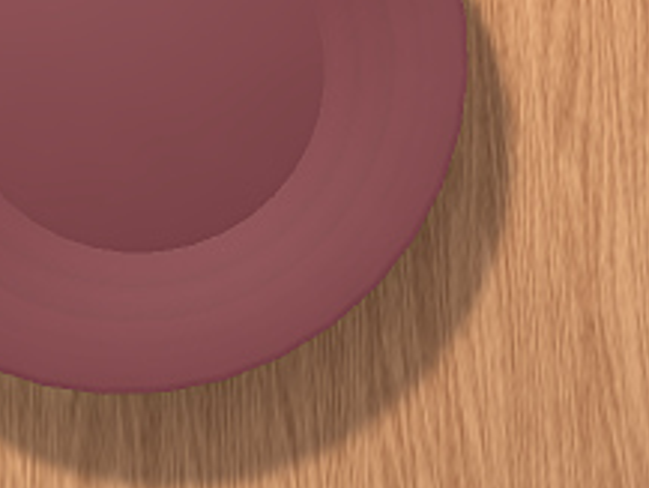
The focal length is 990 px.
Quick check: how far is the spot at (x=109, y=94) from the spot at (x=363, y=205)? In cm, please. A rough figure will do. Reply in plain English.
Around 10 centimeters.
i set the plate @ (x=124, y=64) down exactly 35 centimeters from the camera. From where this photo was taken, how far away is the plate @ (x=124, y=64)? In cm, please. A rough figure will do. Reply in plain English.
35 centimeters.
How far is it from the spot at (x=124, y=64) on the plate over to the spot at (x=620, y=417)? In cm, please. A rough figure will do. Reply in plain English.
Straight line: 21 centimeters.
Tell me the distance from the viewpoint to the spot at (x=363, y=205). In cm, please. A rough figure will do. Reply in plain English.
The depth is 33 centimeters.
